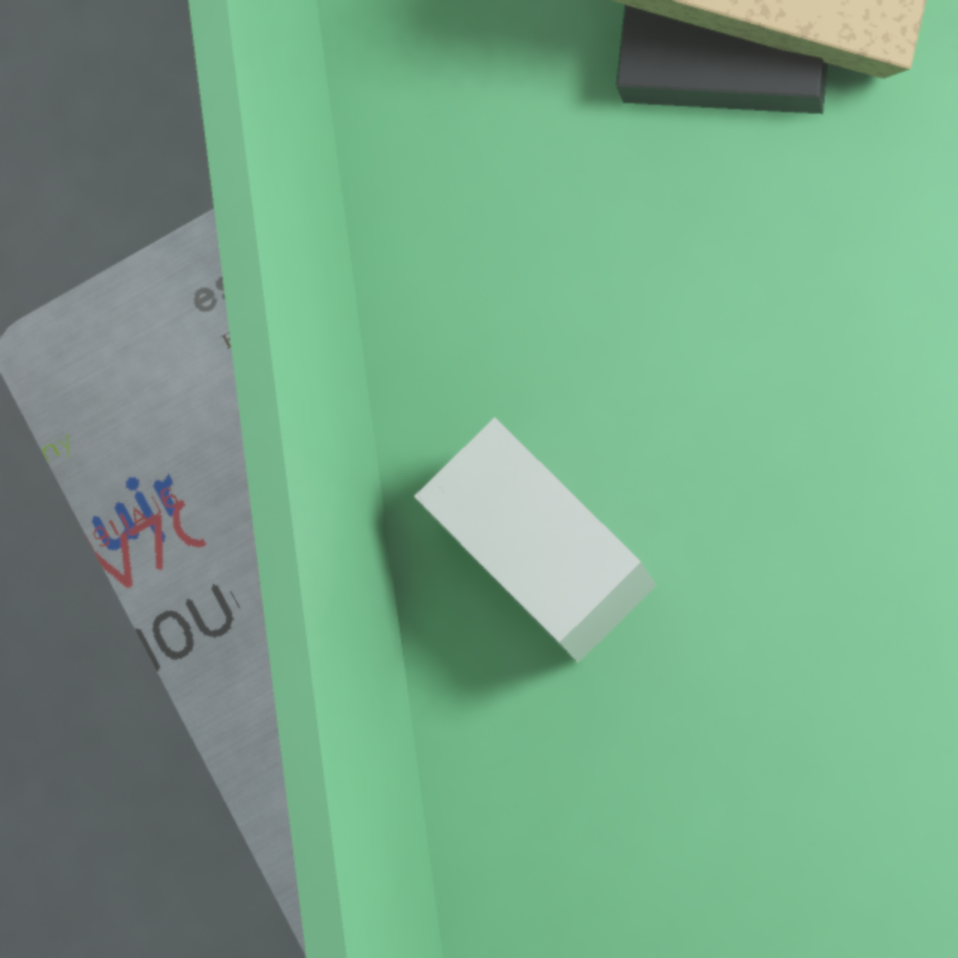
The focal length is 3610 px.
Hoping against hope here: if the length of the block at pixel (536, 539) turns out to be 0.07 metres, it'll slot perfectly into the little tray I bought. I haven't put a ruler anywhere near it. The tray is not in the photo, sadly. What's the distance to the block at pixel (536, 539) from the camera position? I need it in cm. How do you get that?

Physical size: about 8.1 cm
Edge pixels: (454, 457), (619, 622)
Size in pixels = sqrt((619 - 454)^2 + (622 - 457)^2) = 233 px
Distance from the camera = focal length * physical size / size in pixels = 3610 * 8.1 / 233 = 125.5 cm
